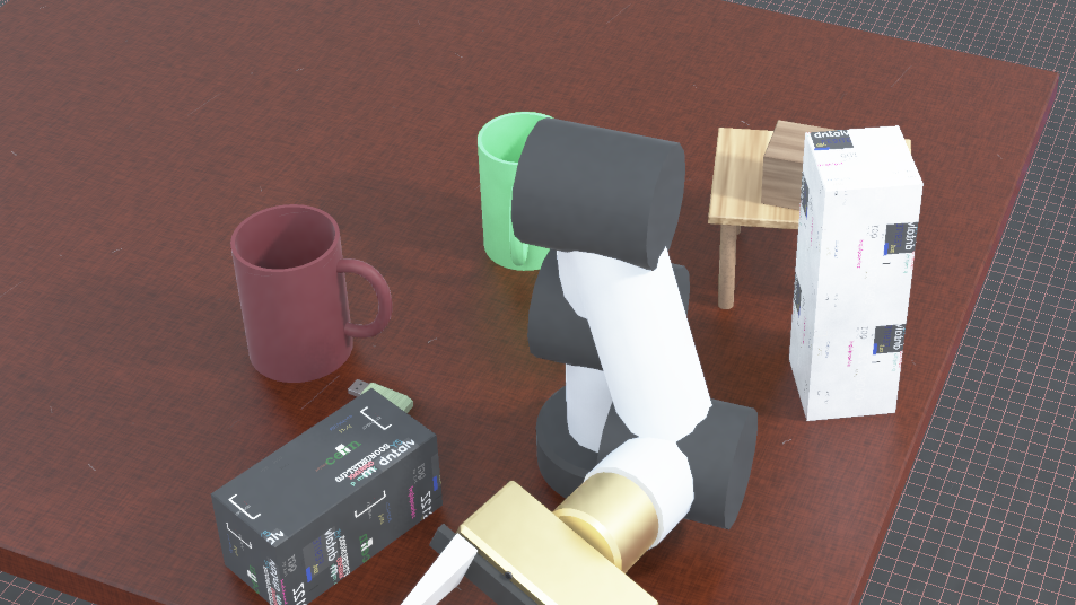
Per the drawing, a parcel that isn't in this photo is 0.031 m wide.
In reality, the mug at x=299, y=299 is 0.1 m wide.
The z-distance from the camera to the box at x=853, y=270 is 1.21 m.
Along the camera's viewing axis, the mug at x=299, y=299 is 1.27 m out.
